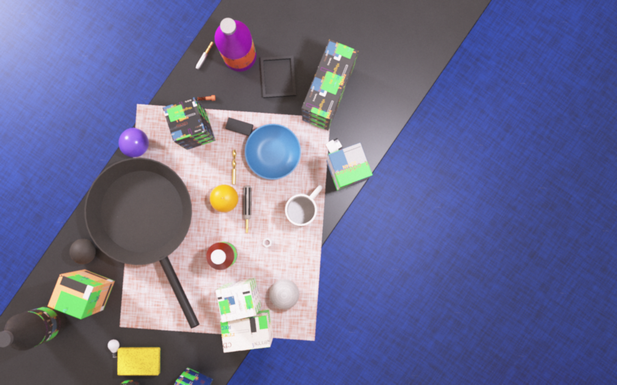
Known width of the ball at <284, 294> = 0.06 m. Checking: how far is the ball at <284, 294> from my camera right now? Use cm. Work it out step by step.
Actual span ≈ 6.0 cm (your figure)
Endpoints: (274, 304), (294, 284)
Apparent span = √((294 − 274)² + (304 − 284)²) = 28 px
Focal length ≈ 880 px
Depth = focal length × actual span / apparent span = 880 × 6.0 / 28 = 188.6 cm
